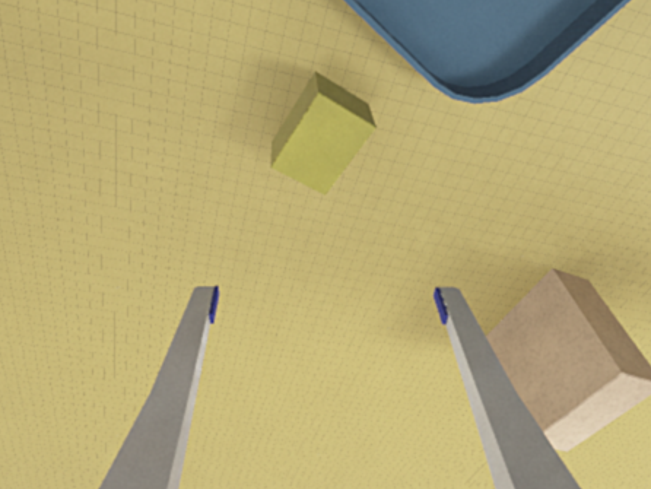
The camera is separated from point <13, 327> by 34.4 cm.
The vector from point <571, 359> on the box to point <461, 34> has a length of 21 cm.
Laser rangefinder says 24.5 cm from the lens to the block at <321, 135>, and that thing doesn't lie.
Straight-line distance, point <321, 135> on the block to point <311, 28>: 5.5 cm.
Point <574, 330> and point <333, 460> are 32 cm apart.
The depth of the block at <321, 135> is 24.5 cm.
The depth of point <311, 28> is 24.2 cm.
